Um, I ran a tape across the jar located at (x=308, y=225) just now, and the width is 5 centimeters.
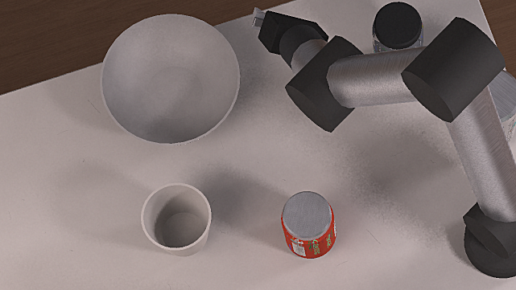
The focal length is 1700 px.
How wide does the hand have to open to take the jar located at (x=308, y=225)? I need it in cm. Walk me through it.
True size = 5.0 cm (from the question)
Answer: 5.0 cm
